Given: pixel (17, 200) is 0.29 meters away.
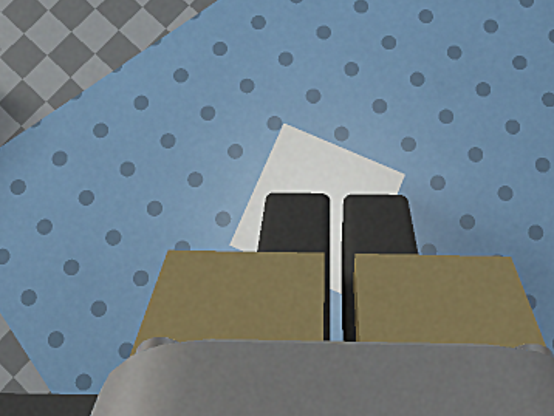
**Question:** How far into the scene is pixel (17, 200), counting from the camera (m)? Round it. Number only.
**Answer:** 0.29

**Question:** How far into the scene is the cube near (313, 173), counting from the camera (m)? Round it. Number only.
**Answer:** 0.23

